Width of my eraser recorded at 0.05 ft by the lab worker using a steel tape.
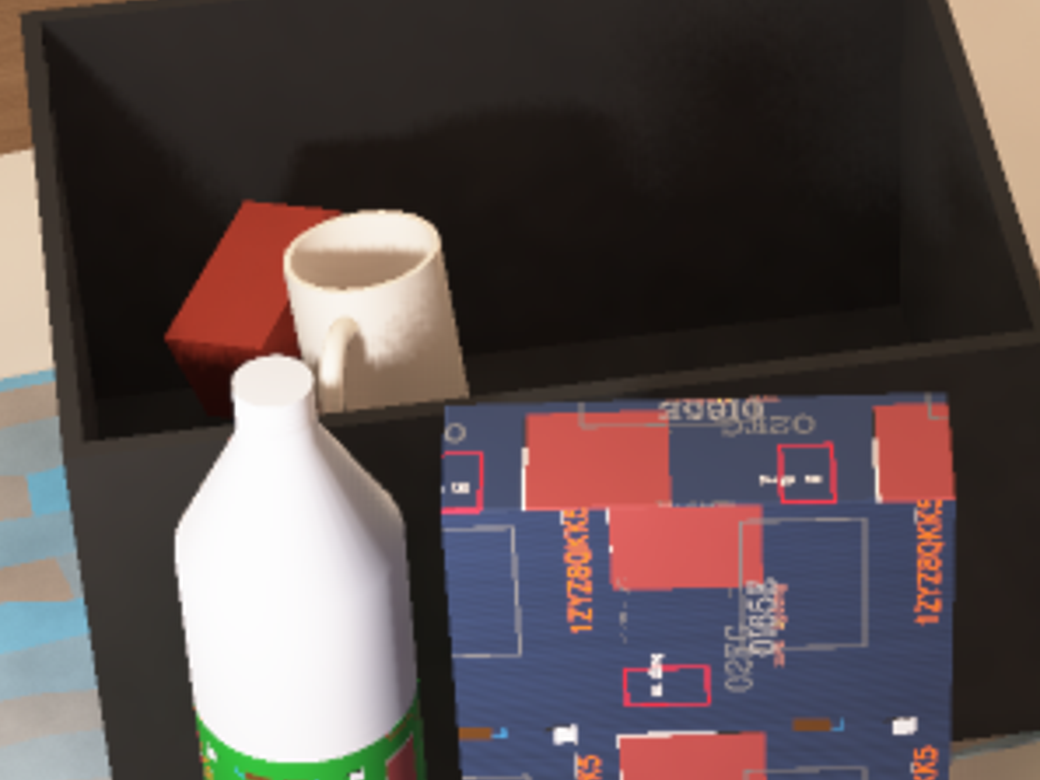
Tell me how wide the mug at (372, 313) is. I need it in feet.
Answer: roughly 0.2 ft
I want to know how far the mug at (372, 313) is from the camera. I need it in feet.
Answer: roughly 6.5 ft
